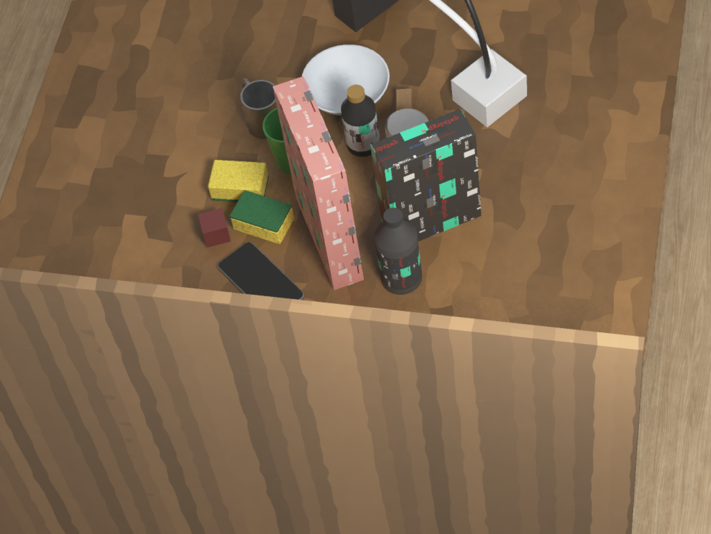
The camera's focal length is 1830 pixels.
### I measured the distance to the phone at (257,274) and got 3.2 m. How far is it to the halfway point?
1.6 m

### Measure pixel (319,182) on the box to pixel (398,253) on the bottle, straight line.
0.22 m

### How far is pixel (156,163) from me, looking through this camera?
3.37 m

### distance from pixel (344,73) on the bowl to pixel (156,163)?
0.39 m

